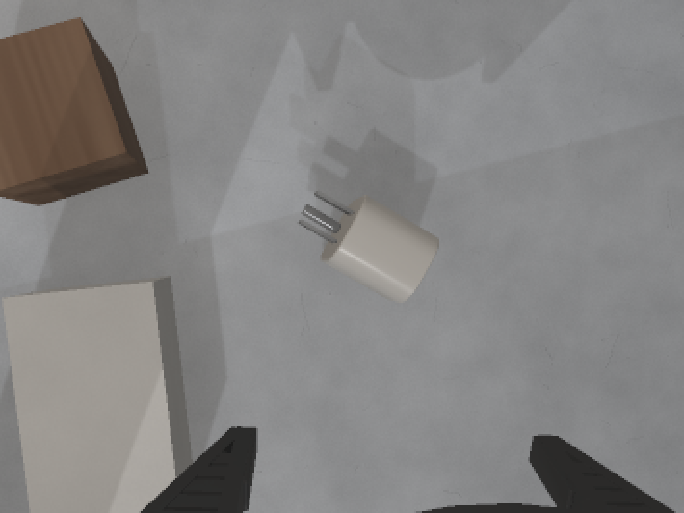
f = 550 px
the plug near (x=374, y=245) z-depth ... 8 inches.
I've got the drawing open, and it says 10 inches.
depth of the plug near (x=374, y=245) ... 10 inches.
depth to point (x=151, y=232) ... 11 inches.
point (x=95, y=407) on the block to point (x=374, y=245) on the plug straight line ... 5 inches.
